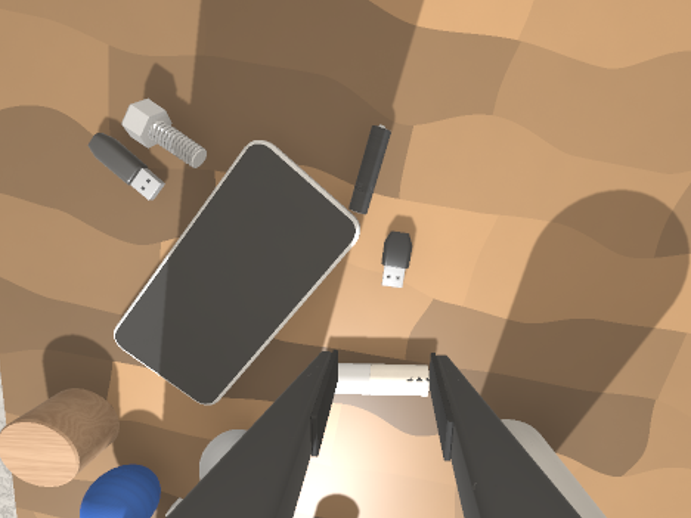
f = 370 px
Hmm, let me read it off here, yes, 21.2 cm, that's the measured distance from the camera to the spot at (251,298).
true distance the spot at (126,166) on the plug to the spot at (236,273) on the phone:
7.5 cm
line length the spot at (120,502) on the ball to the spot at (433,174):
26.2 cm
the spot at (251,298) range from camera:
21.2 cm
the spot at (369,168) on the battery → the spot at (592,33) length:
12.3 cm
